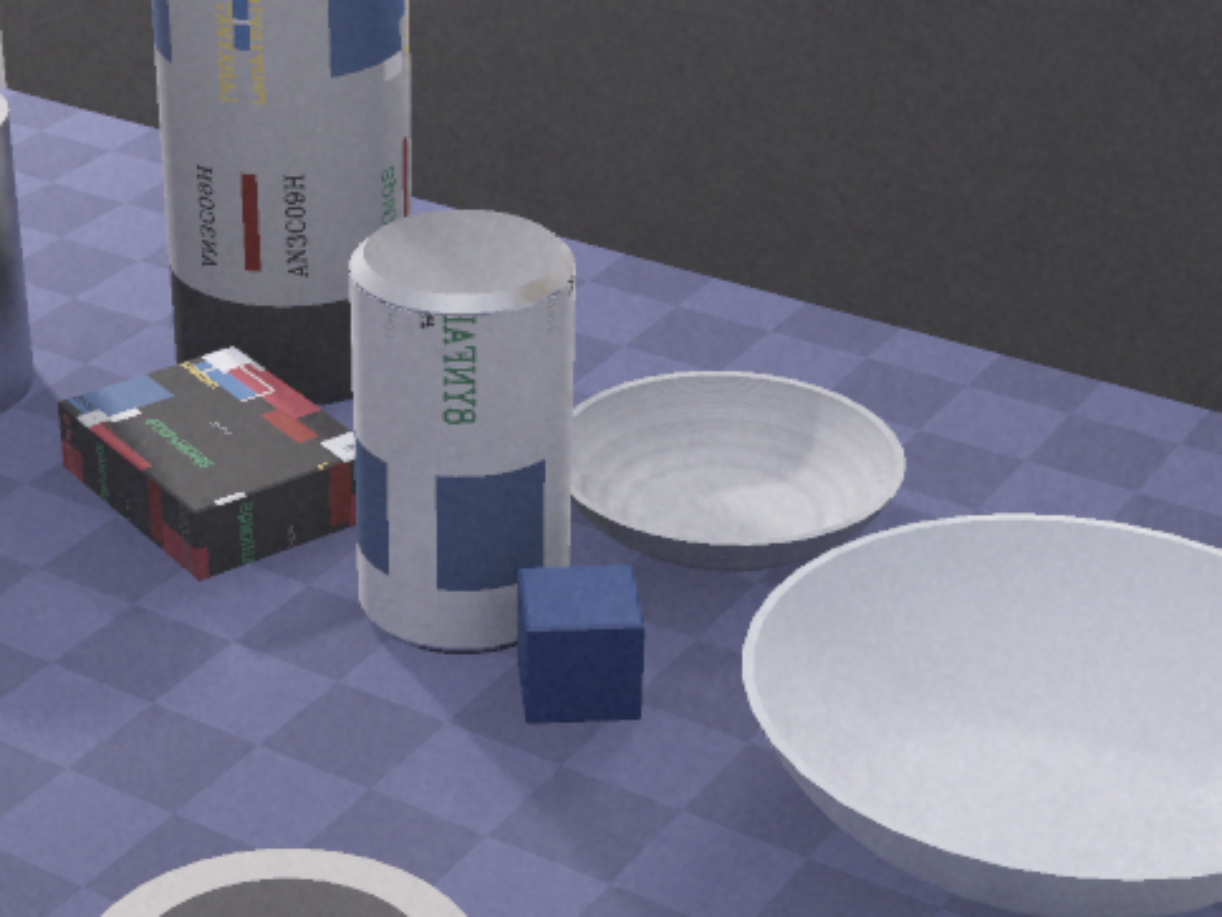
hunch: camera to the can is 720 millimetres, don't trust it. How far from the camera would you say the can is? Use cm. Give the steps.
Actual span ≈ 6.4 cm
Edges: (354, 431), (571, 431)
Span in the image = 571 − 354 = 217 px
Focal length ≈ 2730 px
Distance = focal length × actual span ÷ span in the image = 2730 × 6.4 ÷ 217 = 80.5 cm
